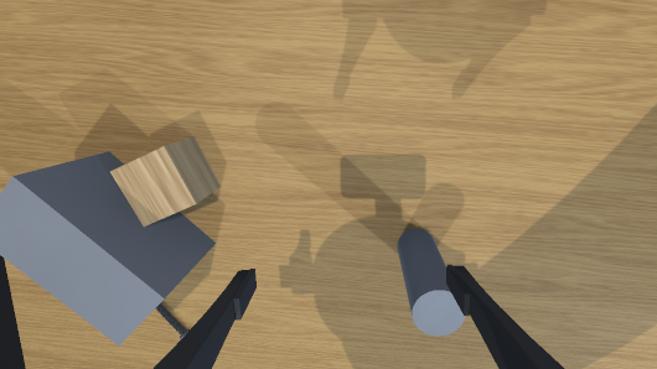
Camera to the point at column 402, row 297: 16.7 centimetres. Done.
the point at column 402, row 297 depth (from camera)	16.7 centimetres
